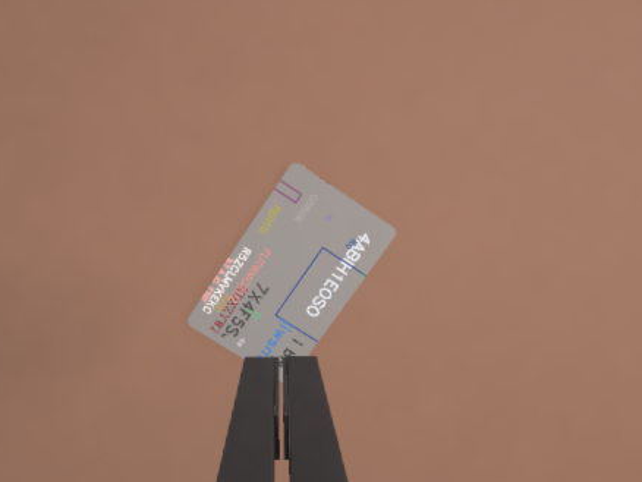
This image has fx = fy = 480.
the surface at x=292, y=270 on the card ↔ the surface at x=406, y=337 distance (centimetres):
6
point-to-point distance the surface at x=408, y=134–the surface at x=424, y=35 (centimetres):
4
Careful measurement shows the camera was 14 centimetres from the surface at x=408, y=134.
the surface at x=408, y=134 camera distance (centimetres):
14
